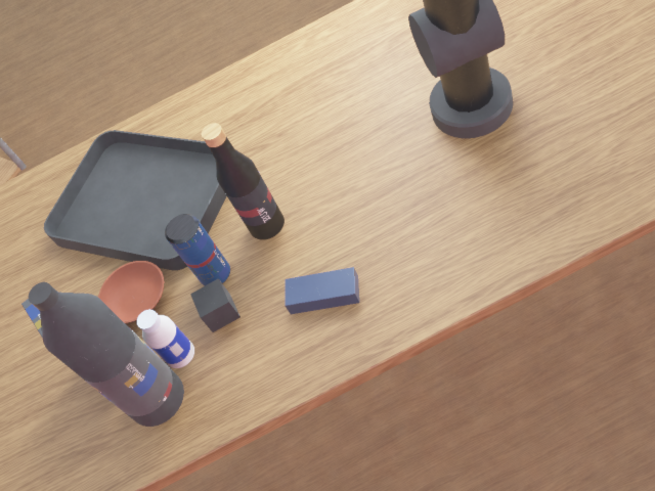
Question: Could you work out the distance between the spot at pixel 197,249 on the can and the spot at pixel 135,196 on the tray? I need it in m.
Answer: 0.292 m.

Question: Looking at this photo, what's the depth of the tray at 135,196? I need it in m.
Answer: 1.463 m.

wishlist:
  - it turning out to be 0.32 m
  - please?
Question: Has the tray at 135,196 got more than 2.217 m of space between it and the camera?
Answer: No.

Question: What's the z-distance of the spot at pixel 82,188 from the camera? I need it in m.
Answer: 1.512 m.

